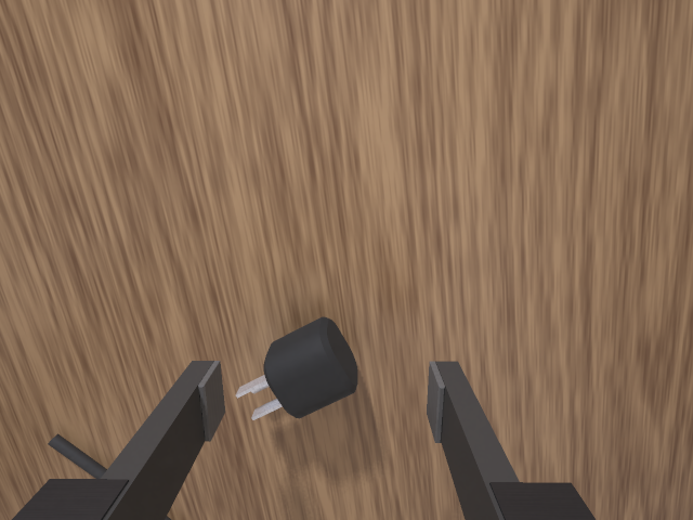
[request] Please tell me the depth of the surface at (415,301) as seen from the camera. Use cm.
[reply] 17.8 cm
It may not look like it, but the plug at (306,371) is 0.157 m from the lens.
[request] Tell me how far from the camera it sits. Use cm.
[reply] 15.7 cm
